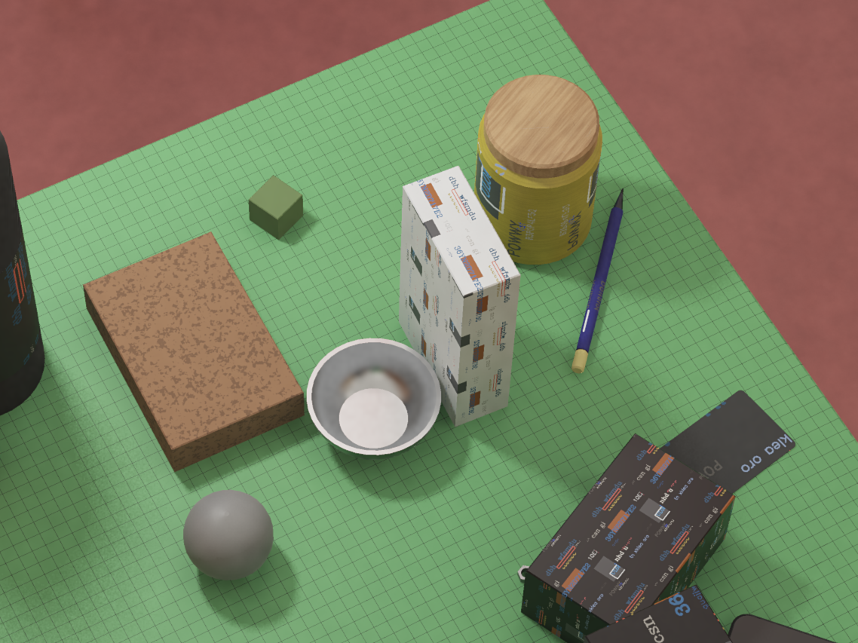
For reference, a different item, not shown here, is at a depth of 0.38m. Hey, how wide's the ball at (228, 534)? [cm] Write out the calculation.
Depth ≈ 173.6 cm
Edge pixels: (183, 535), (273, 535)
Size in the image = 273 − 183 = 90 px
Focal length ≈ 2790 px
Actual size = depth × size in the image / focal length = 173.6 × 90 / 2790 = 5.6 cm
